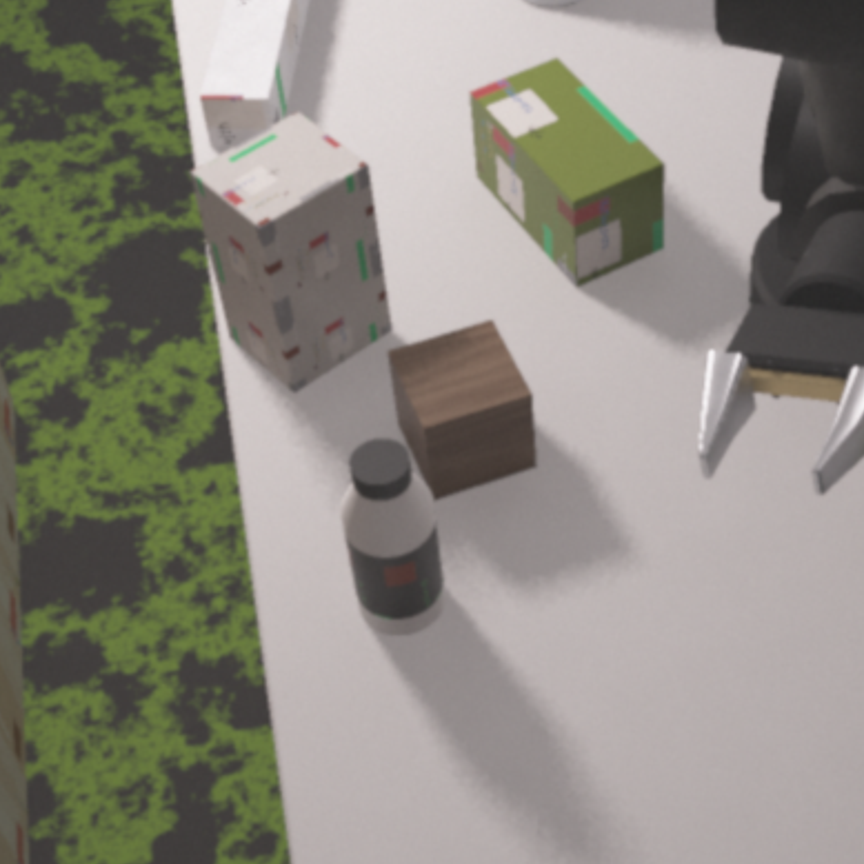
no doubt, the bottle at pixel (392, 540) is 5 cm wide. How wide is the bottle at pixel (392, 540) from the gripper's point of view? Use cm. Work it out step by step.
Actual span = 5.0 cm (from the question)
Answer: 5.0 cm
